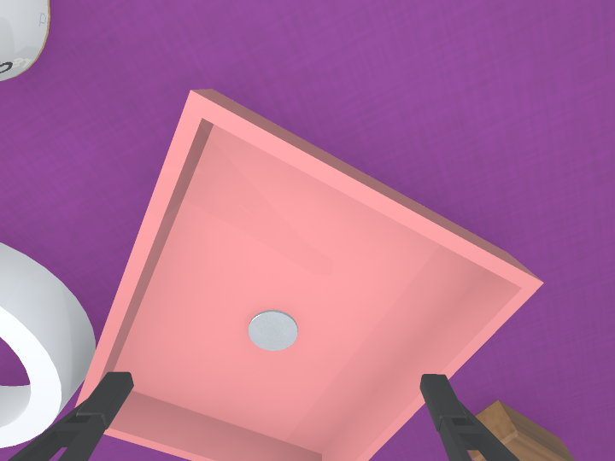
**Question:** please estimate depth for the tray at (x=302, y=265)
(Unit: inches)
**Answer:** approx. 5.3 in

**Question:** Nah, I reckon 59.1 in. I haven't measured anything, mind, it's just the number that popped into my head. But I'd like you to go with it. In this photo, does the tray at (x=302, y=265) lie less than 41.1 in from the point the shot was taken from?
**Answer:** yes

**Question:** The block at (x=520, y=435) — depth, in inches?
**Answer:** approx. 6.1 in

